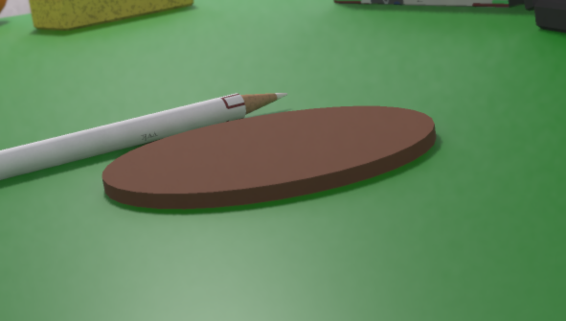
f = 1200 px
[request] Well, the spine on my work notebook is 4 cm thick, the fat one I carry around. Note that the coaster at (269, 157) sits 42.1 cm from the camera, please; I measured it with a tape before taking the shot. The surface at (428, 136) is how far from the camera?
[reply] ~41.8 cm
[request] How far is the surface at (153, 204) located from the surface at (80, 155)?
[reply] ~10.4 cm
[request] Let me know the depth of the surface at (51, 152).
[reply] ~48.5 cm
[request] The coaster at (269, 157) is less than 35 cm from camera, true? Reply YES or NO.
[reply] NO
